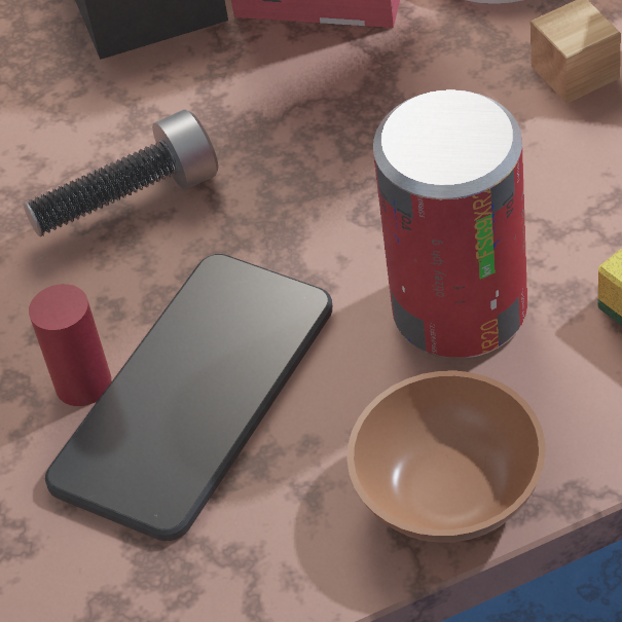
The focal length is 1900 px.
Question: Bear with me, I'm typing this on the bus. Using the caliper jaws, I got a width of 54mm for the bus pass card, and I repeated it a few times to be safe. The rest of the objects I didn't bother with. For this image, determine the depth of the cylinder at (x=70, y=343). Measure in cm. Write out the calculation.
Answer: True size: about 2.6 cm
Edge pixels: (42, 354), (98, 336)
Size in the image = sqrt((98 - 42)^2 + (354 - 336)^2) = 59 px
Distance = focal length * true size / size in the image = 1900 * 2.6 / 59 = 83.7 cm
